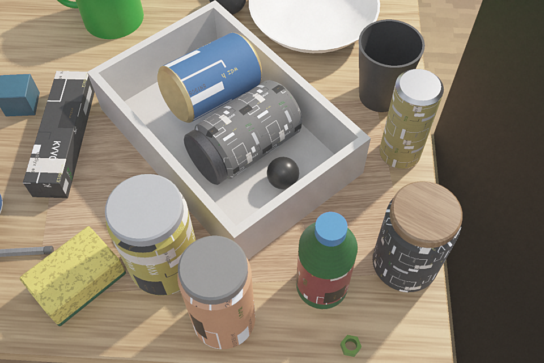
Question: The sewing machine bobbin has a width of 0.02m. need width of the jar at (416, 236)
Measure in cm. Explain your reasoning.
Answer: Distance from the camera ≈ 61.0 cm
Edge pixels: (383, 220), (449, 253)
Size in the image = √((449 - 383)² + (253 - 220)²) = 74 px
Focal length ≈ 610 px
Physical size = distance from the camera · size in the image / focal length = 61.0 · 74 / 610 = 7.4 cm
